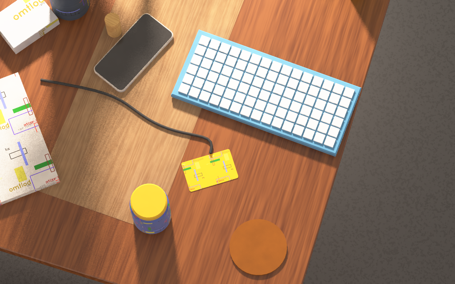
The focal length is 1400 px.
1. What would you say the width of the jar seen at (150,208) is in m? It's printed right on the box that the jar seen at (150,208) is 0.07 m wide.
0.07
